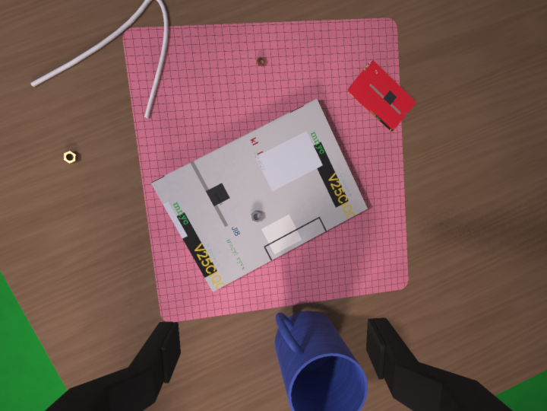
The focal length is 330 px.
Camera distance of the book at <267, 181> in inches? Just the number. 16.9
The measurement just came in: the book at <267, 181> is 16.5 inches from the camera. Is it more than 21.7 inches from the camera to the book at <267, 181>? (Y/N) N
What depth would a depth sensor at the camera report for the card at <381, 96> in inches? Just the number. 17.3
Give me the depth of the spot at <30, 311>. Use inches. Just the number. 16.2
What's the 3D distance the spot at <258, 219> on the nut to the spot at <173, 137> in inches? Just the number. 5.8
